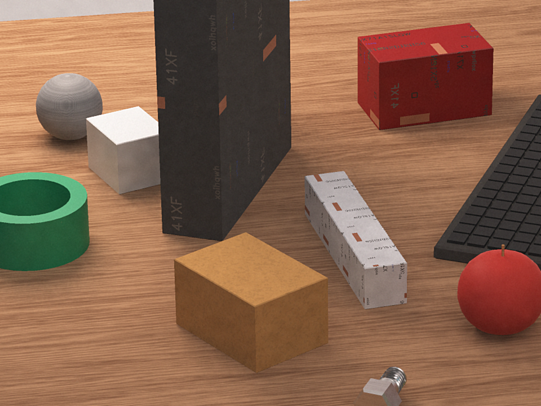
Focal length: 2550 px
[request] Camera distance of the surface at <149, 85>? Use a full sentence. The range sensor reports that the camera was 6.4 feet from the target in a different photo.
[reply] In camera coordinates, the surface at <149, 85> has a depth of 8.8 feet.
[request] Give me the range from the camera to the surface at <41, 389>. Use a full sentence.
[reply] The distance from the camera to the surface at <41, 389> is 6.9 feet.
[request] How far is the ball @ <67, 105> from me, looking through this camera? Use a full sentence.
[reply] The distance between the lens and the ball @ <67, 105> is 8.2 feet.
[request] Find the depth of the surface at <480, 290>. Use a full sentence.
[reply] Seen from the camera, the surface at <480, 290> lies at a depth of 7 feet.
